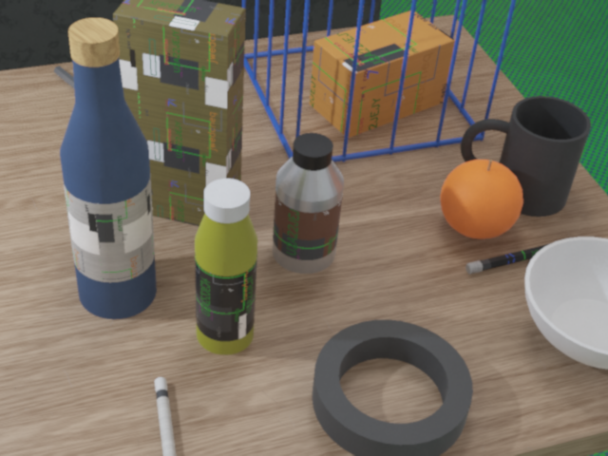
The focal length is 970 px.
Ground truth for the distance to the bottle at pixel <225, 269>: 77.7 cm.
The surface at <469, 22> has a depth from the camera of 330.4 cm.
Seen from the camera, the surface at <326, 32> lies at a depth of 126.3 cm.
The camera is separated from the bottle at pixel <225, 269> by 77.7 cm.
